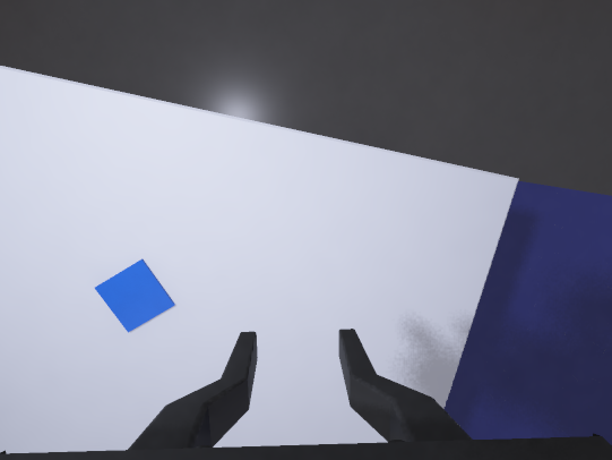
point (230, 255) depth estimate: 0.29 meters
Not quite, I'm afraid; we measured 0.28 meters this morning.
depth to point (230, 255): 0.28 meters
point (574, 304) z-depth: 0.47 meters
